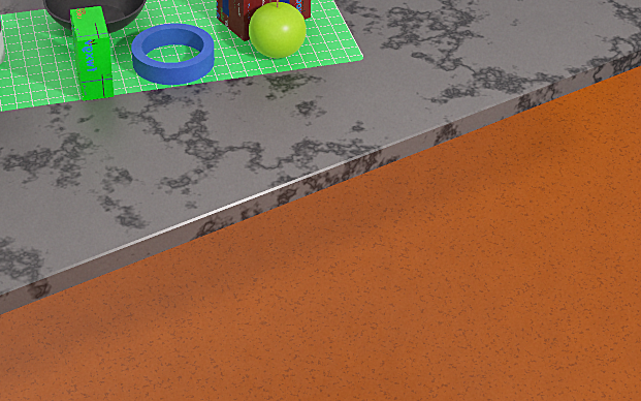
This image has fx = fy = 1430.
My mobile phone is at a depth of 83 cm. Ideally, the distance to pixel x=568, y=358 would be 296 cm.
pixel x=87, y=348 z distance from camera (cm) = 250
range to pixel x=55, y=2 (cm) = 181
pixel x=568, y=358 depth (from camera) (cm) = 250
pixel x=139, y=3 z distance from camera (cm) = 181
